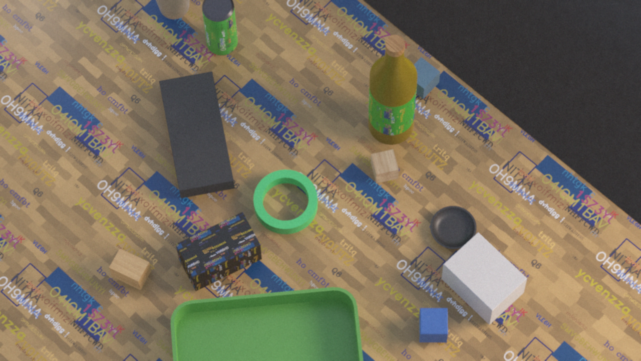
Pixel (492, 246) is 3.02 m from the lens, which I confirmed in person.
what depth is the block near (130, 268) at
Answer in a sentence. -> The depth is 3.04 m.
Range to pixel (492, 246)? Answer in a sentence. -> That's 3.02 m.
